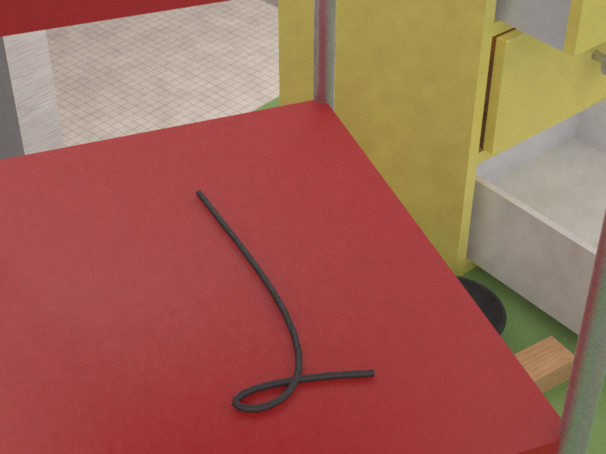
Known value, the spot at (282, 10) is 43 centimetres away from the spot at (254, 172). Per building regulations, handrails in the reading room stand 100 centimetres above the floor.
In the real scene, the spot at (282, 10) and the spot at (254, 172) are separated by 43 centimetres, point to point.
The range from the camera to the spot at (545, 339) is 92 centimetres.
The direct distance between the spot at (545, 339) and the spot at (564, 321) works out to 4 centimetres.
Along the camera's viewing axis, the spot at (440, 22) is 90 centimetres out.
